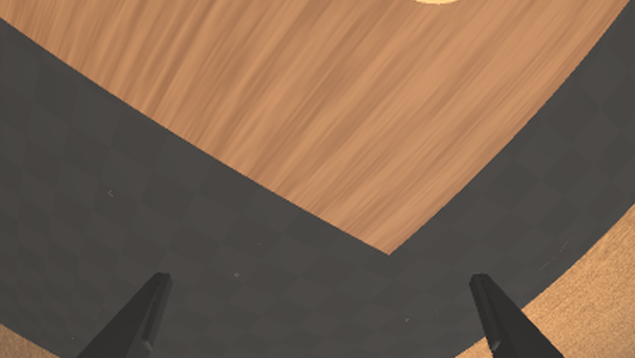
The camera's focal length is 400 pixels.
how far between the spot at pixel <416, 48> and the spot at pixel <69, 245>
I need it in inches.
The Euclidean distance from the spot at pixel <416, 48> to the spot at pixel <69, 245> measures 9.6 in.

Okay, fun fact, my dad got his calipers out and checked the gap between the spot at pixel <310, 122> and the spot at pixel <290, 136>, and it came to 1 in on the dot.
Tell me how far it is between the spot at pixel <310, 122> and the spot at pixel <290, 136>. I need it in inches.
Between the spot at pixel <310, 122> and the spot at pixel <290, 136>, the distance is 1 in.

